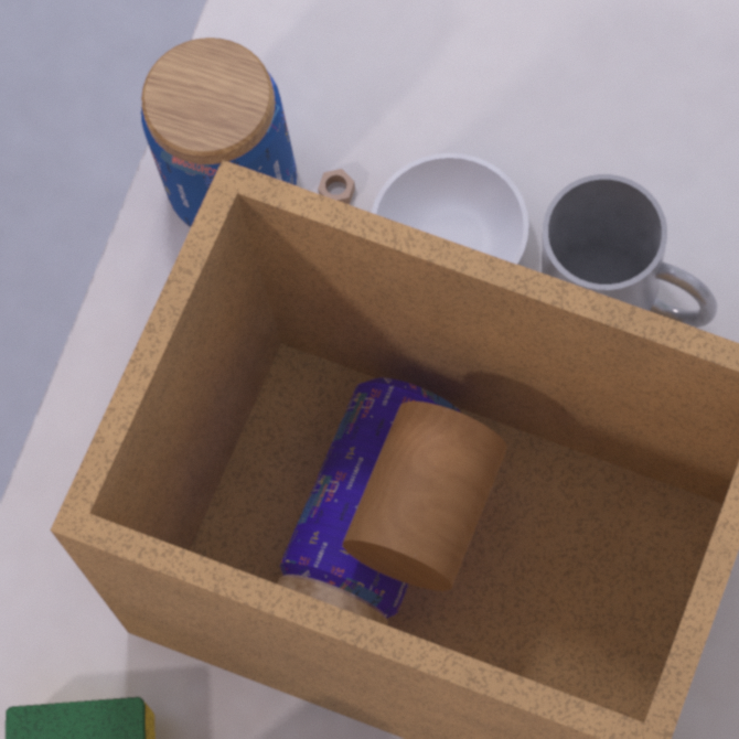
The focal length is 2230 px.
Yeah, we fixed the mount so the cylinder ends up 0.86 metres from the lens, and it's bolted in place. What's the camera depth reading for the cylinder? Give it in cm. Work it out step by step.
Distance from the camera ≈ 86.0 cm (from the question)
Answer: 86.0 cm
